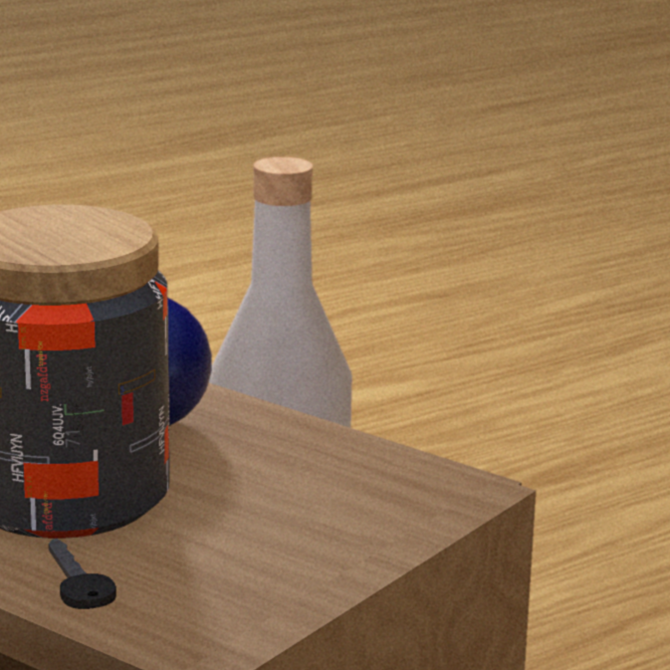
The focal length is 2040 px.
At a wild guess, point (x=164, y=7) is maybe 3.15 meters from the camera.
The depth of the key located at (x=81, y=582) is 0.71 meters.
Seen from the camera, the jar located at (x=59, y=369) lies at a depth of 0.72 meters.
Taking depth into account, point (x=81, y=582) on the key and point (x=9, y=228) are 0.13 meters apart.
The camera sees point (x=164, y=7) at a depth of 2.8 meters.
